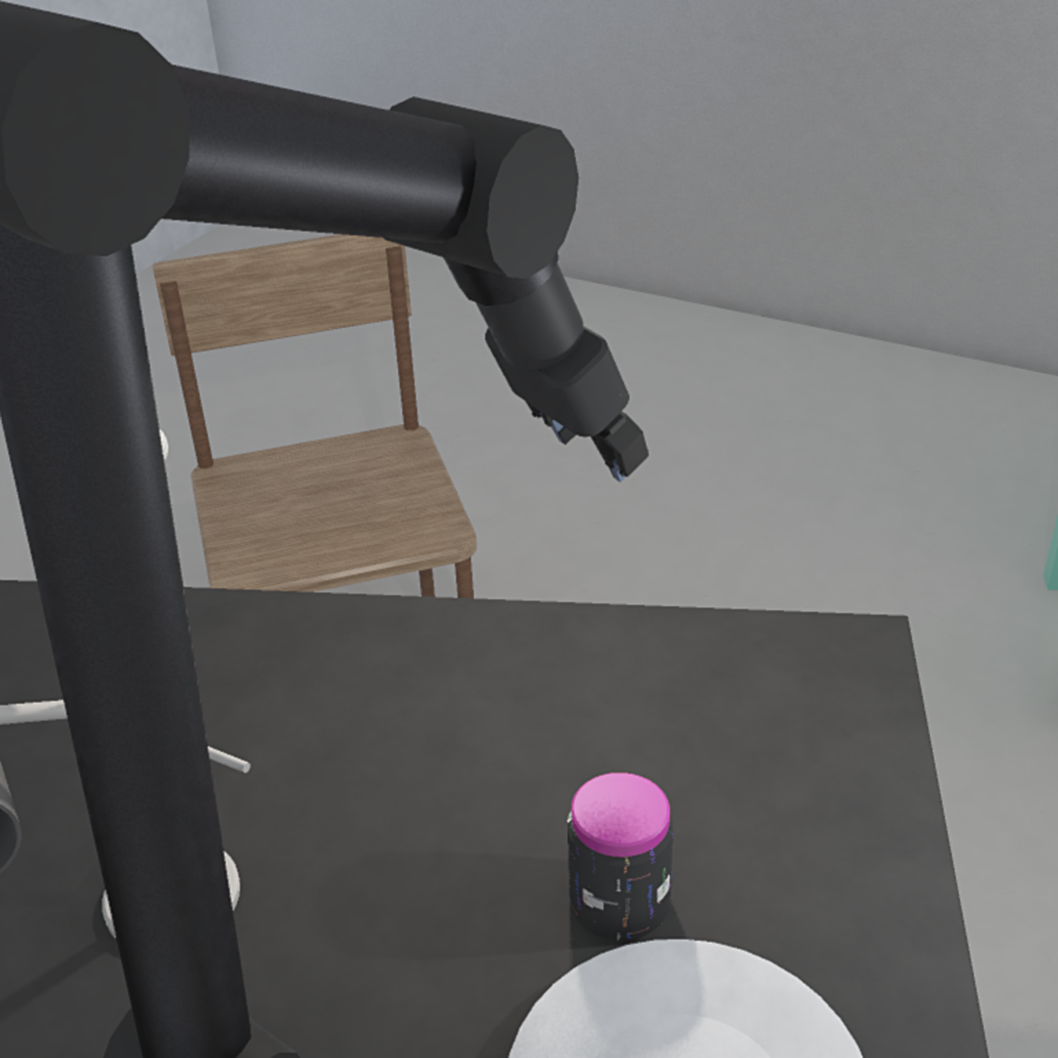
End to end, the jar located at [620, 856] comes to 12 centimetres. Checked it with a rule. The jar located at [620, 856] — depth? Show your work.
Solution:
Physical size = 12.0 cm (as stated)
Edge pixels: (620, 773), (620, 938)
Size in pixels = 938 - 773 = 165 px
Focal length: about 1370 px
Depth = focal length * physical size / size in pixels = 1370 * 12.0 / 165 = 99.6 cm
